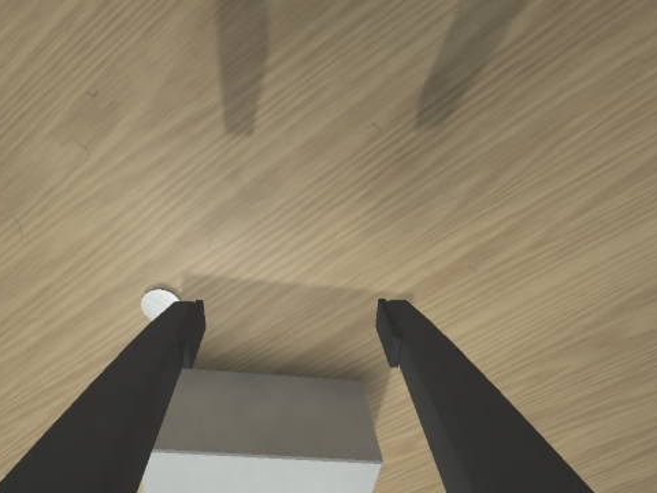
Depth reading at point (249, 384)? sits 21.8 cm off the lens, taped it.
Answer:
21.8 cm.
